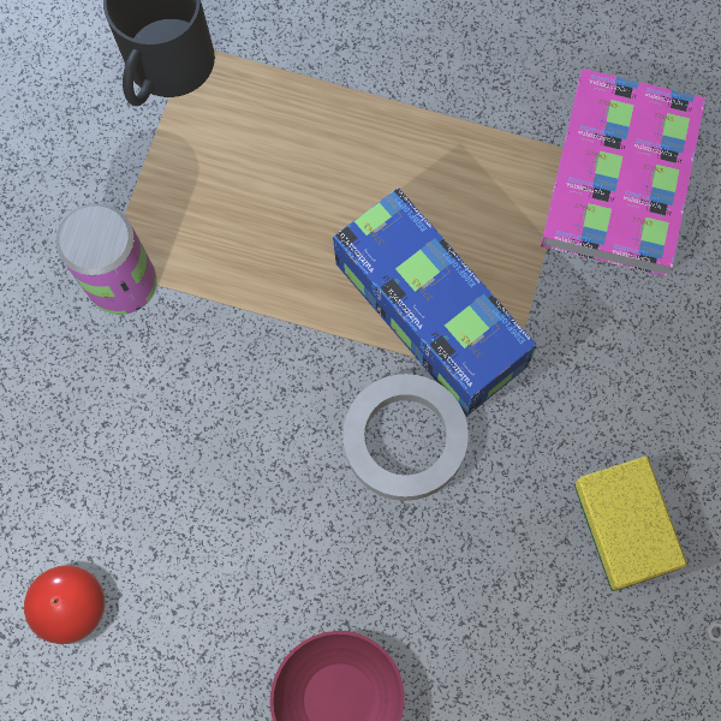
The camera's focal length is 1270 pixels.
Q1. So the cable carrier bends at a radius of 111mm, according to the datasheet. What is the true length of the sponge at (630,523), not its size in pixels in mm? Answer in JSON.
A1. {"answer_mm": 106}

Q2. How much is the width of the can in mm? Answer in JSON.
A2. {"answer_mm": 63}

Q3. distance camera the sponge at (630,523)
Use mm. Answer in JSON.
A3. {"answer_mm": 1151}

